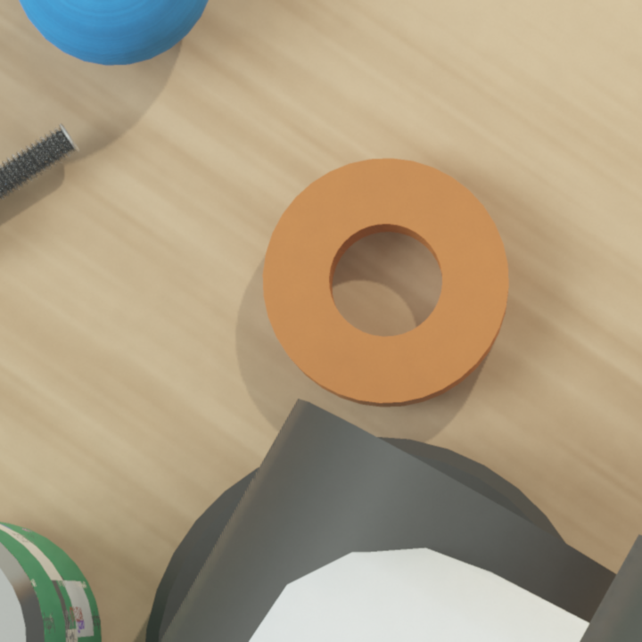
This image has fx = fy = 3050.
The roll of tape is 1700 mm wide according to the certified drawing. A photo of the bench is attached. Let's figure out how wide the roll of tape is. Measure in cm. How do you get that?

1700 mm can't be right, so I'll go by the picture.
Distance from the camera ≈ 85.9 cm
Opposite edges: (263, 266), (507, 298)
Size in pixels = √((507 − 263)² + (298 − 266)²) = 246 px
Physical size = distance from the camera × size in pixels ÷ focal length = 85.9 × 246 ÷ 3050 = 6.9 cm
